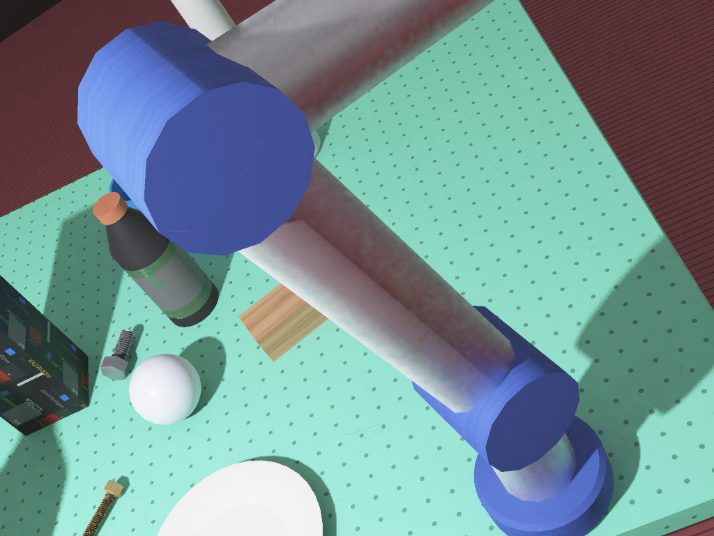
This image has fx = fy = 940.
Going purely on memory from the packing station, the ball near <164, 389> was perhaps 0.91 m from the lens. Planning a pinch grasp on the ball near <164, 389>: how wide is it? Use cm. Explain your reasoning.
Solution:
Distance ≈ 87.2 cm
Endpoints: (139, 414), (190, 364)
Size in the image = √((190 − 139)² + (414 − 364)²) = 71 px
Actual size = distance × size in the image / focal length = 87.2 × 71 / 940 = 6.6 cm
